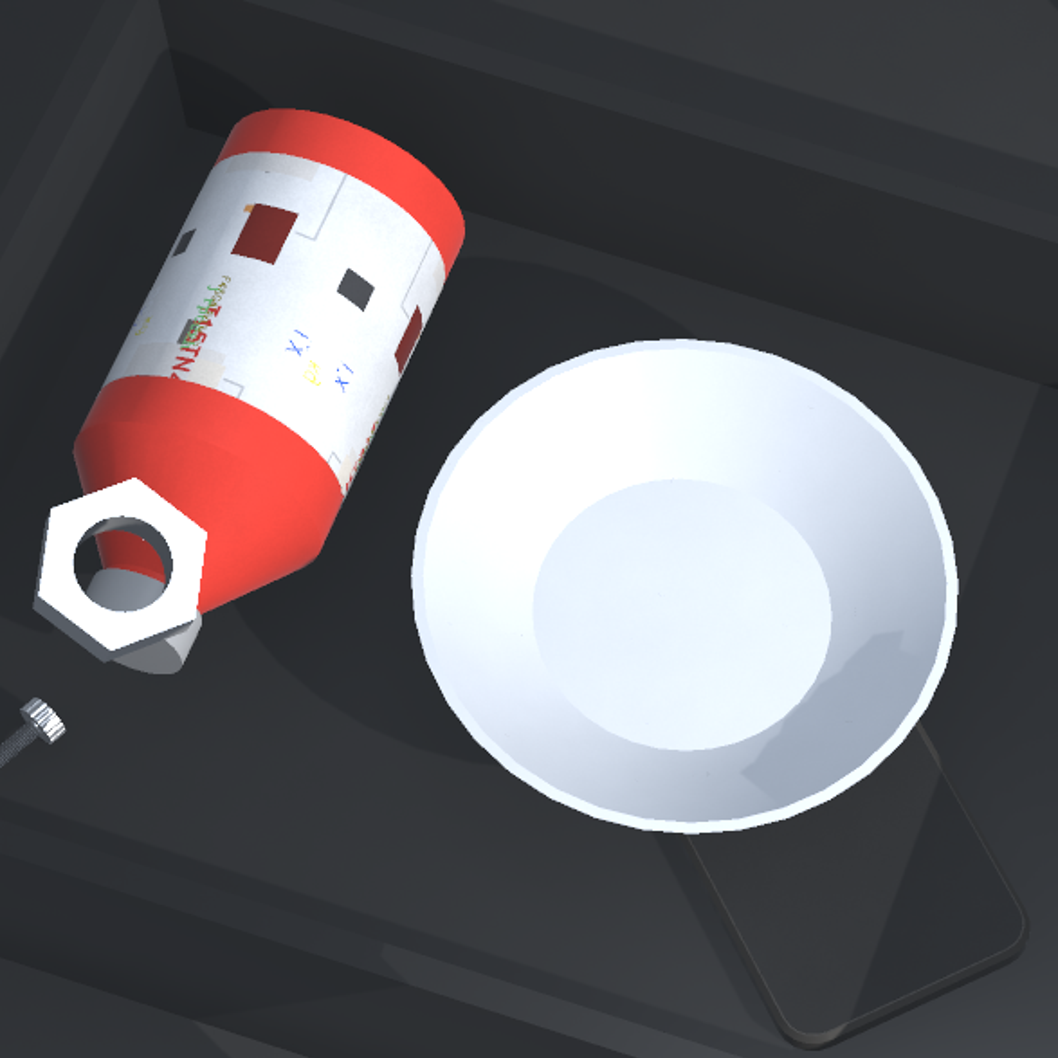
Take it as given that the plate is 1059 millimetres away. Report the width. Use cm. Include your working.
Distance = 105.9 cm (as stated)
Edges: (419, 519), (949, 652)
Size in the image = sqrt((949 - 419)^2 + (652 - 519)^2) = 546 px
Focal length: about 3980 px
Physical size = distance * size in the image / focal length = 105.9 * 546 / 3980 = 14.5 cm
